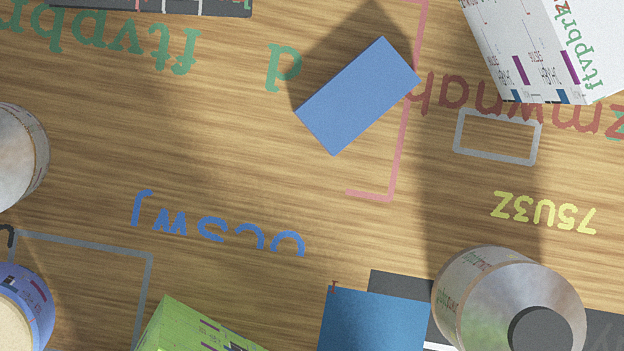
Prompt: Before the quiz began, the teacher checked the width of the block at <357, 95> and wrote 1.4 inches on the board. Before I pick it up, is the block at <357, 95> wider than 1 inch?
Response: yes

